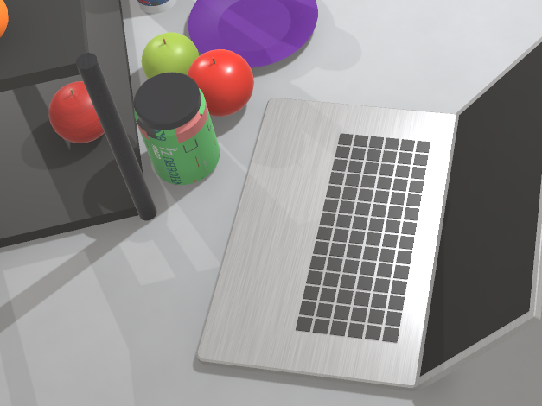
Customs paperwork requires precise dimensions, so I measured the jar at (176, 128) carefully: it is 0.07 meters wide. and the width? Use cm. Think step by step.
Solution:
Real size ≈ 7.0 cm (your figure)
Answer: 7.0 cm
